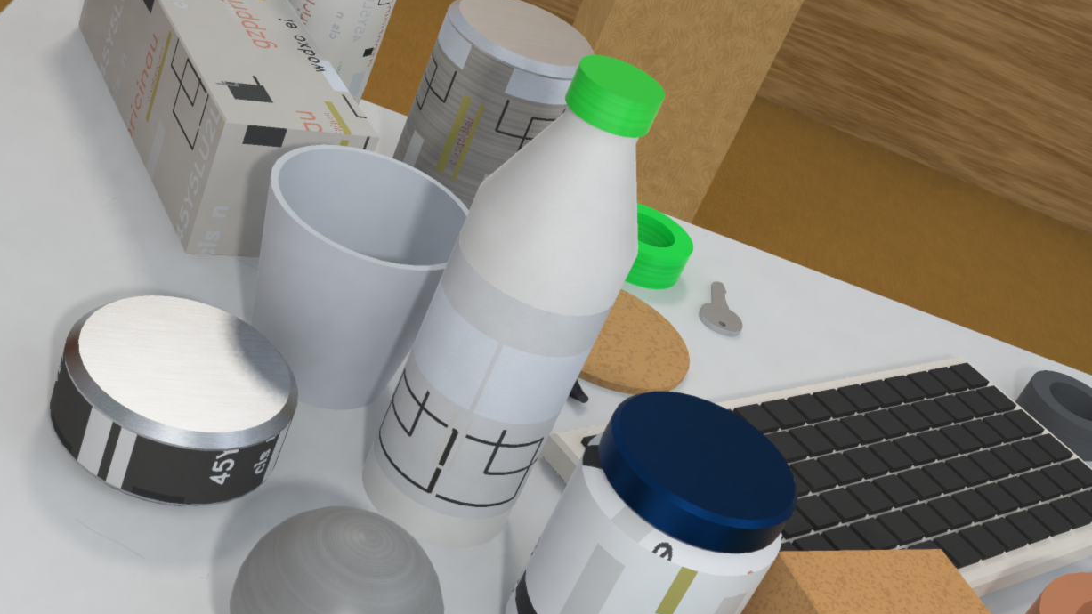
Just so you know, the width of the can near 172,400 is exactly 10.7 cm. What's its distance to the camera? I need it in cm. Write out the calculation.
True size ≈ 10.7 cm (given)
Edges: (57, 371), (286, 431)
Apparent size = √((286 − 57)² + (431 − 371)²) = 237 px
Focal length ≈ 1570 px
Depth = focal length × true size ÷ apparent size = 1570 × 10.7 ÷ 237 = 70.9 cm
